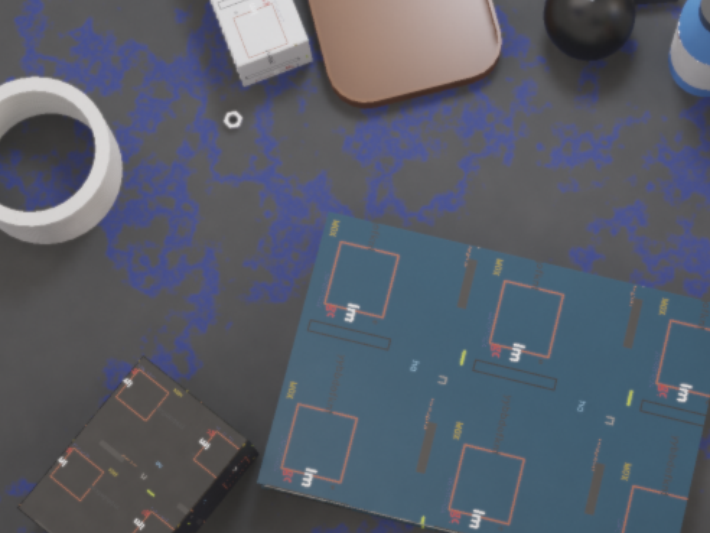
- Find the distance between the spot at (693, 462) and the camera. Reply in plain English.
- Maybe 1.22 metres.
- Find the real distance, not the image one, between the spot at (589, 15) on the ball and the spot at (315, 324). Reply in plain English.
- Around 0.249 metres.
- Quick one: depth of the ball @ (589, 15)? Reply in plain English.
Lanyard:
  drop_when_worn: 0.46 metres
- About 1.252 metres from the camera.
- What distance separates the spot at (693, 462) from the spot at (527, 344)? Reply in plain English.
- ~0.12 metres
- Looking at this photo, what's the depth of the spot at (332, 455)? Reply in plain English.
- It's about 1.231 metres away.
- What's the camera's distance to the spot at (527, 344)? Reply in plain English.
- 1.24 metres or so.
